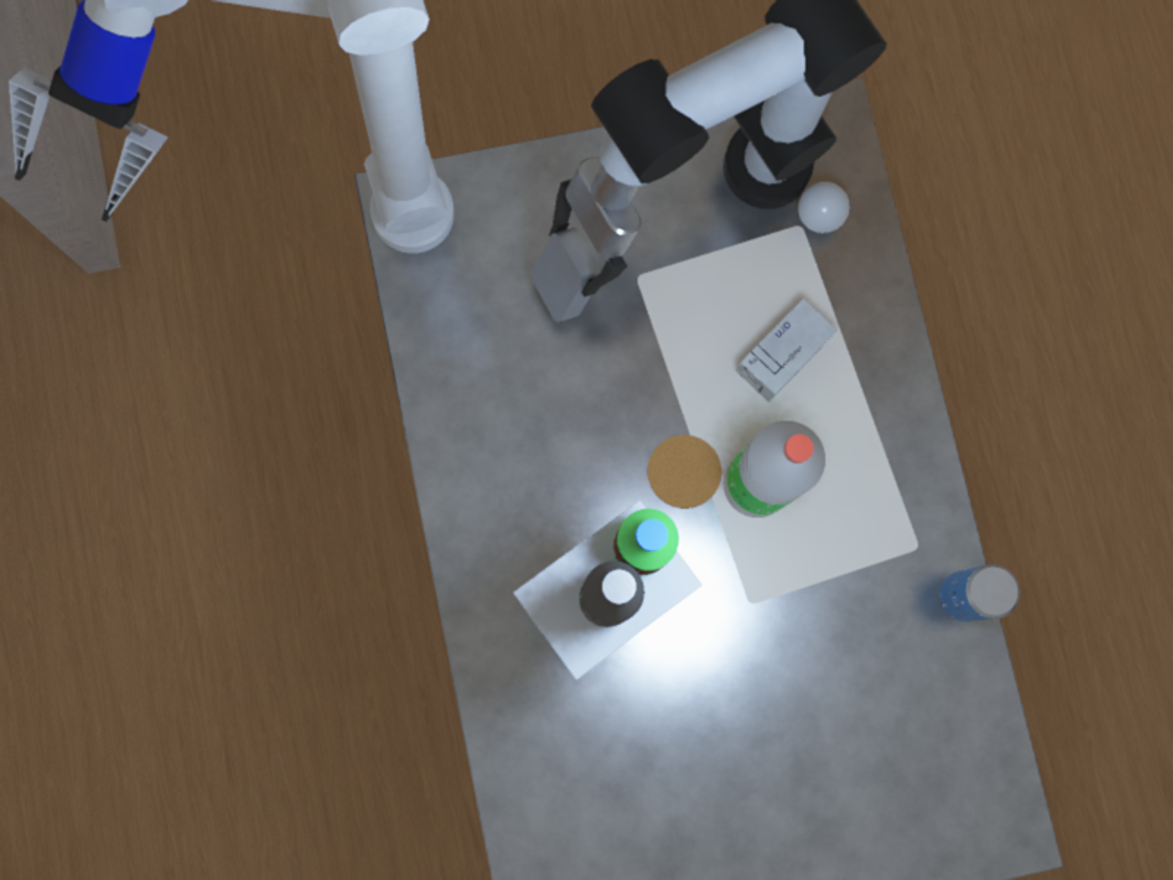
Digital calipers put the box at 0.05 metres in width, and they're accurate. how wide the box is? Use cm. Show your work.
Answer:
Real size = 5.0 cm, as given
So the width is 5.0 cm.
